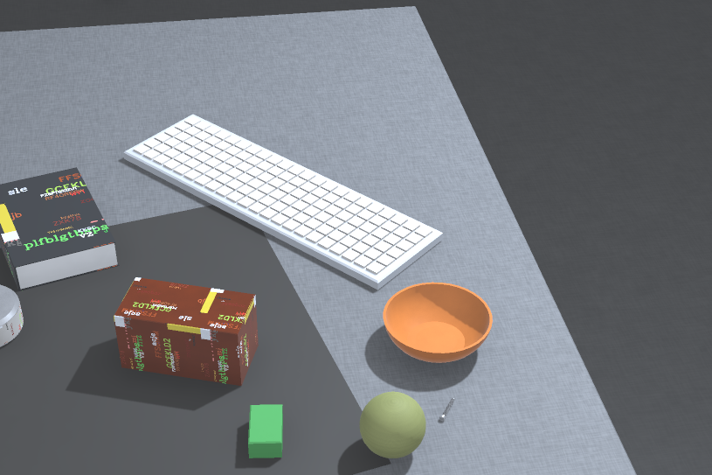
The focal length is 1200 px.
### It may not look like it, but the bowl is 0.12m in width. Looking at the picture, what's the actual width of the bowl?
0.12m

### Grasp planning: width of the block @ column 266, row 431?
0.033m

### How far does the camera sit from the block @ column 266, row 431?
1.205m

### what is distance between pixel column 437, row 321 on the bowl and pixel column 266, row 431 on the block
0.269m

